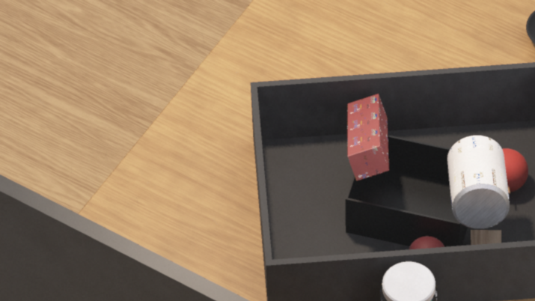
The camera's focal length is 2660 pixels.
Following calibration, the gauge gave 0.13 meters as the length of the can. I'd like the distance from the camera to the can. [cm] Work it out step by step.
Real size = 13.0 cm (your figure)
Endpoints: (473, 135), (483, 228)
Size in the image = sqrt((483 - 473)^2 + (228 - 135)^2) = 94 px
Distance = focal length * real size / size in the image = 2660 * 13.0 / 94 = 367.9 cm
